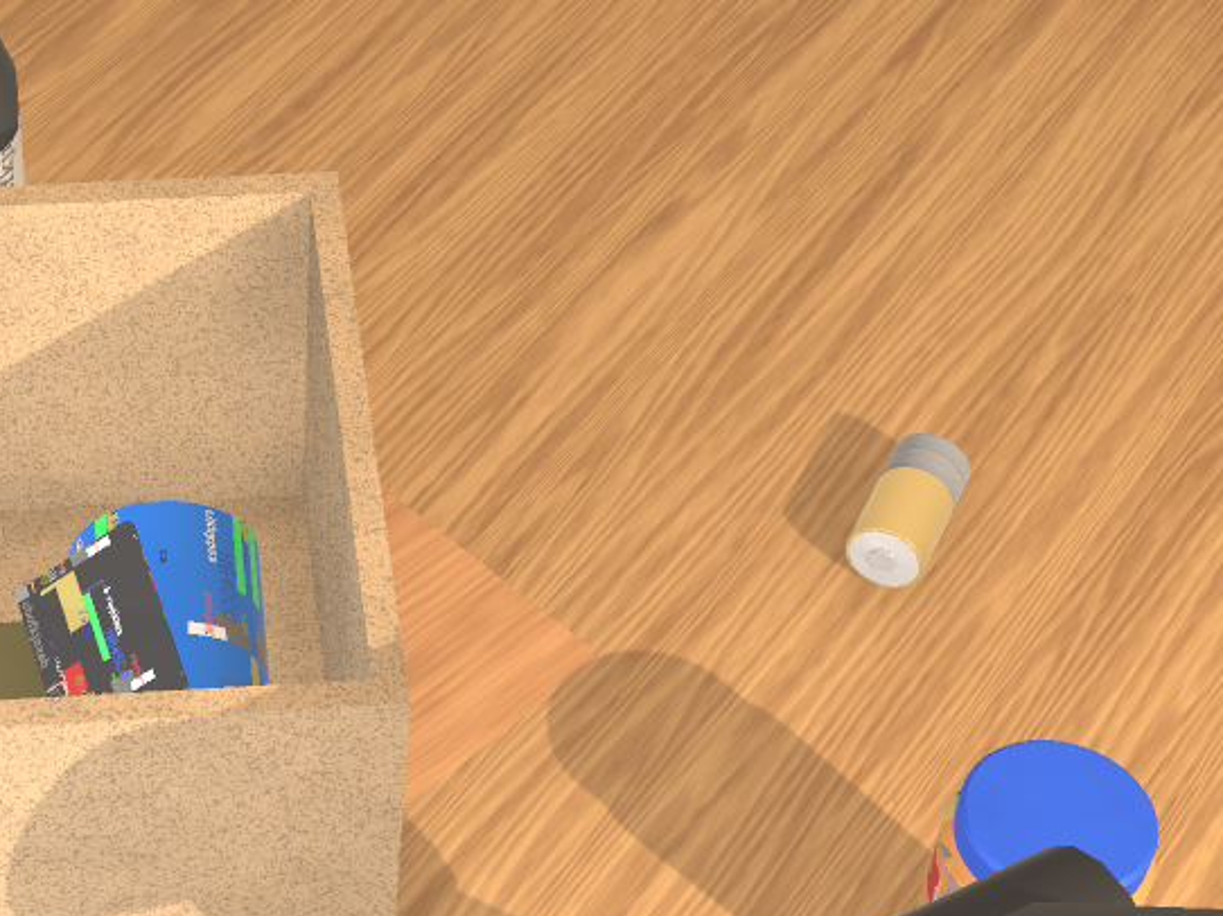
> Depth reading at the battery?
121.8 cm.
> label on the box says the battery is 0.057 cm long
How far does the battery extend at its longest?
That 0.057 cm doesn't fit this picture. I'd estimate 6.8 cm.
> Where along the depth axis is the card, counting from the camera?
106.4 cm.
